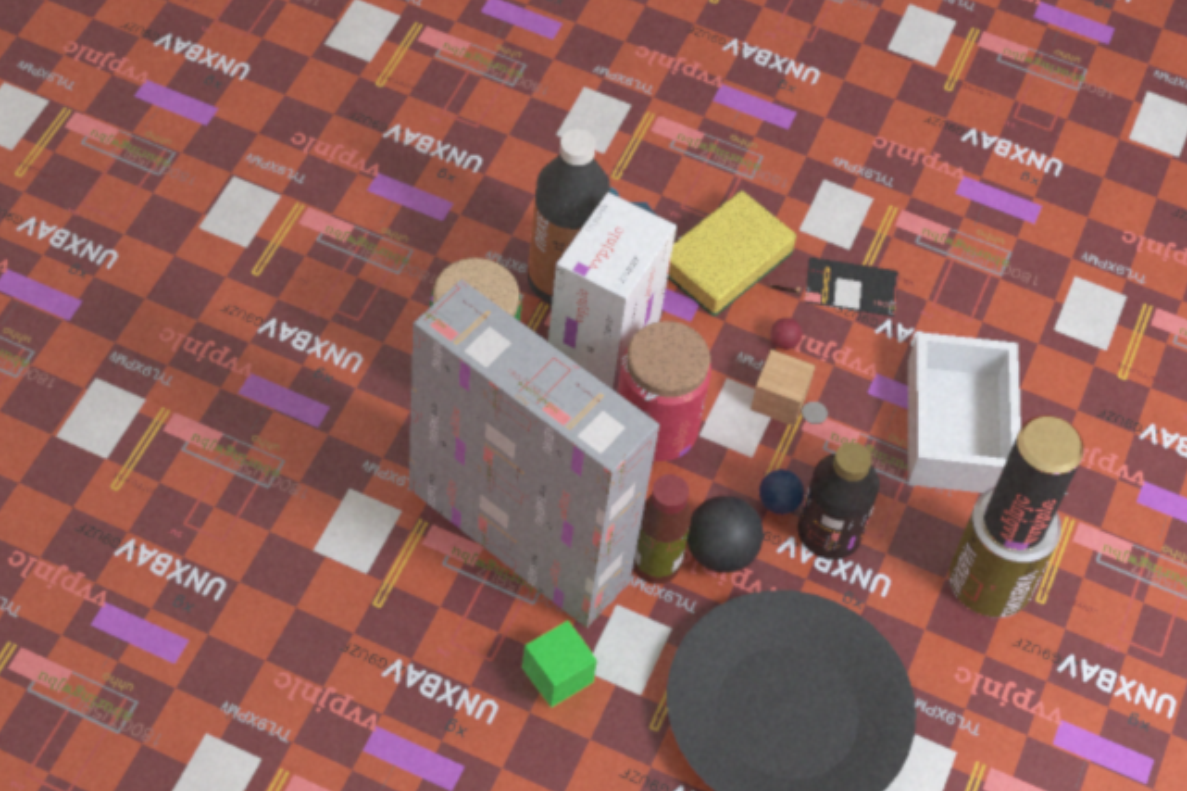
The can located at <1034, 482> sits 6.1 ft from the camera.
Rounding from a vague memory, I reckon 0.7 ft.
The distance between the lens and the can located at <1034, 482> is 6.1 ft.
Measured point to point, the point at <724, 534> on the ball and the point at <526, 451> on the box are 0.7 ft apart.
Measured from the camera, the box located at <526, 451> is 6.1 ft away.
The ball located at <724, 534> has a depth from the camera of 6.5 ft.
